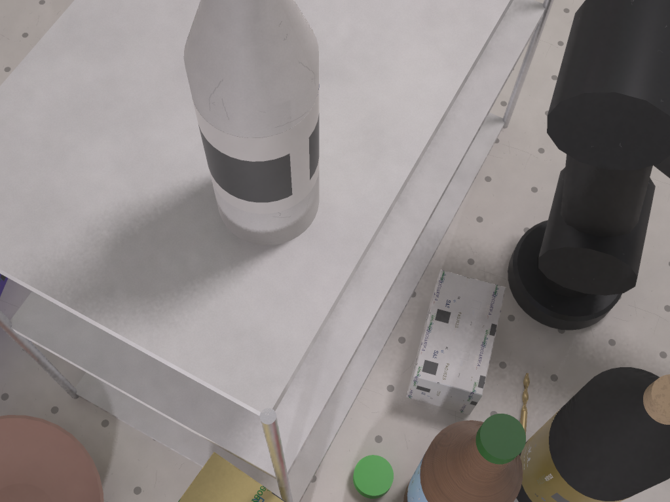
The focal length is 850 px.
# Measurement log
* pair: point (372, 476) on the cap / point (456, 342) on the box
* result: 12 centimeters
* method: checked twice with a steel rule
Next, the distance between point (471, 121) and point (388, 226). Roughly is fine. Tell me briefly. Straight line: 10 centimeters.
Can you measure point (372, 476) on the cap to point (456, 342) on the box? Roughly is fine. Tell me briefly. From what you told me, 12 centimeters.
